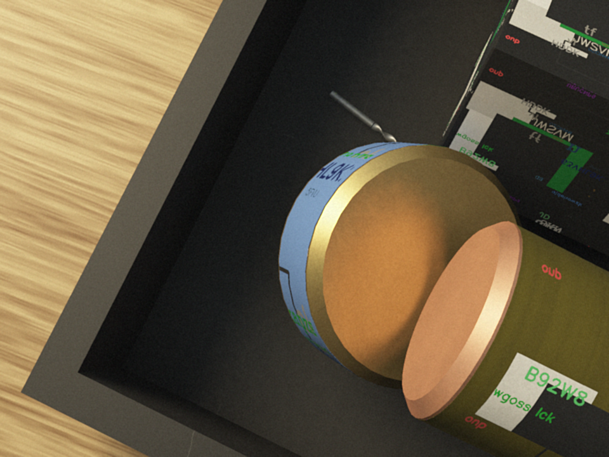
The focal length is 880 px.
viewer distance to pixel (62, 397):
29.1 cm
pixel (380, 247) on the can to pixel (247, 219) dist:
9.3 cm
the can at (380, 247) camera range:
29.3 cm
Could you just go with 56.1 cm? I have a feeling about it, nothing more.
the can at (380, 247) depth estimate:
29.3 cm
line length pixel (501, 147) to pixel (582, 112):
3.5 cm
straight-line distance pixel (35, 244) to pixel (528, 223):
20.7 cm
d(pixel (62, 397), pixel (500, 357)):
14.4 cm
